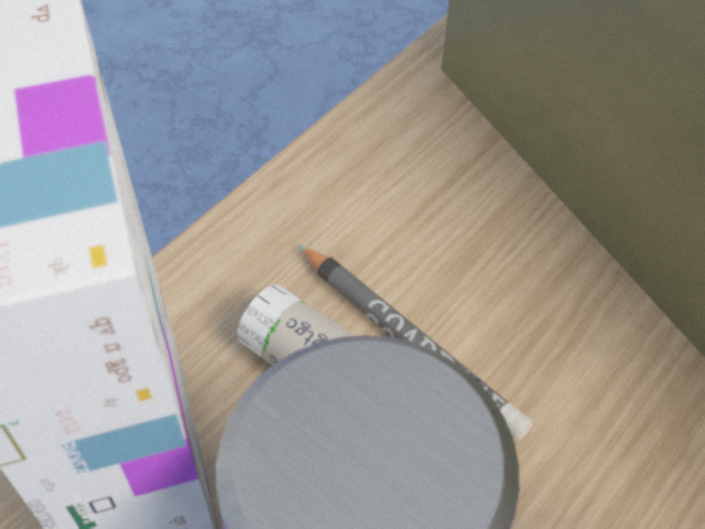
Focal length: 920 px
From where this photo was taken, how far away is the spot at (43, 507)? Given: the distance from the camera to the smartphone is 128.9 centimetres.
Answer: It's roughly 21.7 centimetres from the lens.
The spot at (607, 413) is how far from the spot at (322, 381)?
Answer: It comes to 16.8 centimetres.
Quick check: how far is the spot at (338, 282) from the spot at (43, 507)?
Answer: I'd say 16.9 centimetres.
